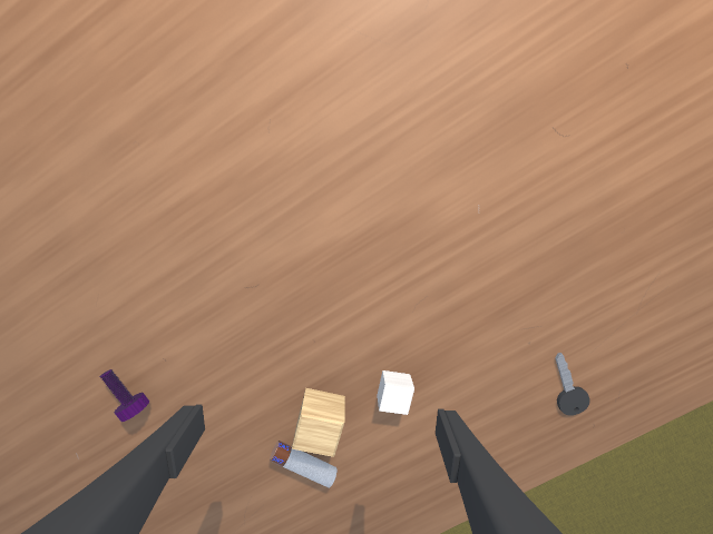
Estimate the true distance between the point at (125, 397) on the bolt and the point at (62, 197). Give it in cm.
13.5 cm
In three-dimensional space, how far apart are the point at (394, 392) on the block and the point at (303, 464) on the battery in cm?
9.1 cm
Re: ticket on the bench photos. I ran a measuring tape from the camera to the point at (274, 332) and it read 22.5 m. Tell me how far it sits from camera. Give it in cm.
It looks closer to 22.5 cm, so I'd double-check that 22.5 m.
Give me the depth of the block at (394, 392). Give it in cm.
22.1 cm
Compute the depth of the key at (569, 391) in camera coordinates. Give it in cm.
24 cm
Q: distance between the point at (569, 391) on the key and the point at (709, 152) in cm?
17.6 cm
